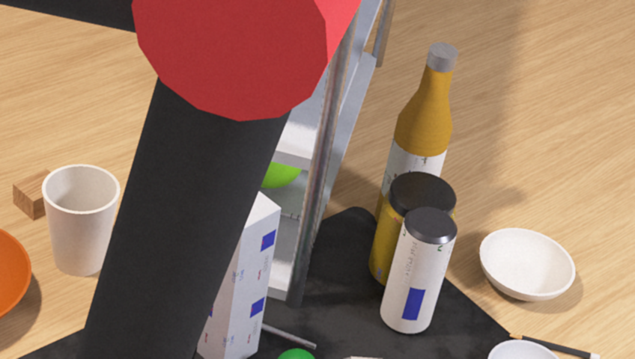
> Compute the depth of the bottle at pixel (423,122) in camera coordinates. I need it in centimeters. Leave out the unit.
119.3
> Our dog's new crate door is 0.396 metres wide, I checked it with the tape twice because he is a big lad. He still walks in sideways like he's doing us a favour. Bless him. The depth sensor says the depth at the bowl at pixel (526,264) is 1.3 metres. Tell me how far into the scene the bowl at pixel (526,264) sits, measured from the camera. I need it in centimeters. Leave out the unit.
130
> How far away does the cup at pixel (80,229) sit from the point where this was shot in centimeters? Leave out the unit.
113.4
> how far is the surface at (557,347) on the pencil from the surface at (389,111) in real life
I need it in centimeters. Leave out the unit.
43.1
